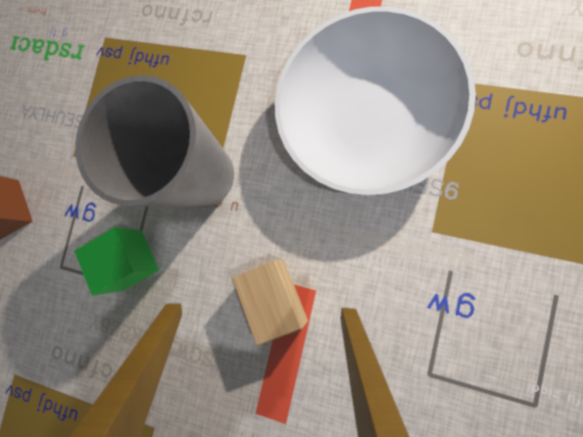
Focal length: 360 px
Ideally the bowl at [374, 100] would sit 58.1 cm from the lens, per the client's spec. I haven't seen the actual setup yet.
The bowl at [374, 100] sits 24.1 cm from the camera.
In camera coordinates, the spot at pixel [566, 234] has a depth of 21.7 cm.
